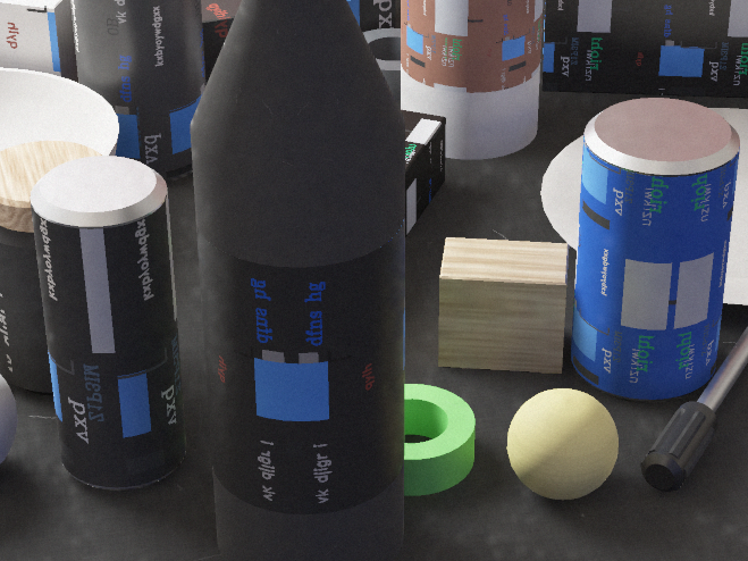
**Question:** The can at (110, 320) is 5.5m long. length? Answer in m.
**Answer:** It looks closer to 0.139m, so I'd double-check that 5.5m.

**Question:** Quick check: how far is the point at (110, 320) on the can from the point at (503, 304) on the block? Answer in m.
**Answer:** 0.191m

